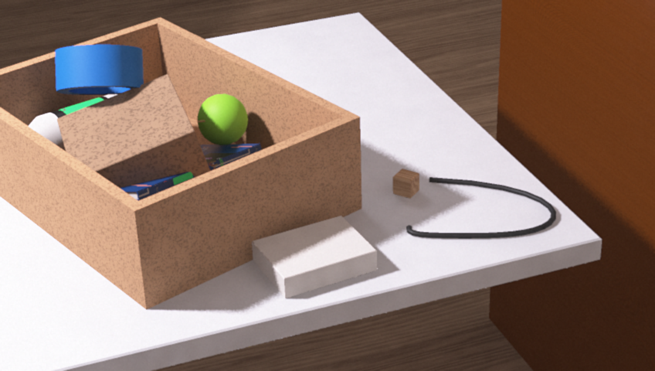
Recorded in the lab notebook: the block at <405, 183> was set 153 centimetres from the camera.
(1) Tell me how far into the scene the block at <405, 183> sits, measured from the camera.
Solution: 153 centimetres.
